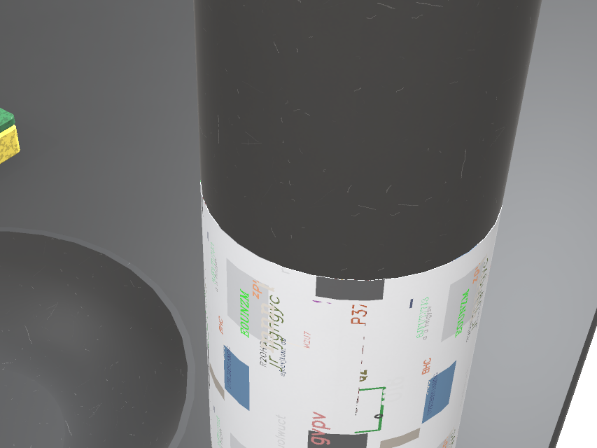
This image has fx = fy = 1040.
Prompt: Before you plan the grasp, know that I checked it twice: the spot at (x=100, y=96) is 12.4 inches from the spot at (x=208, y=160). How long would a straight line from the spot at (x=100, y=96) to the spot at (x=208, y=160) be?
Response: 12.4 inches.

